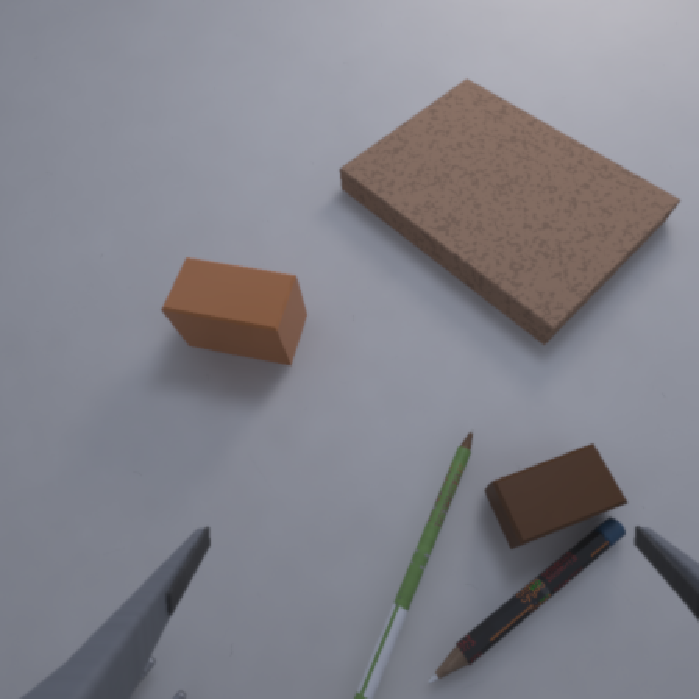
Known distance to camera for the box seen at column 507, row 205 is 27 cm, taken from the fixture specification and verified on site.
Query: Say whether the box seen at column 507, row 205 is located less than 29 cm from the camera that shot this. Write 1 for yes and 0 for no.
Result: 1
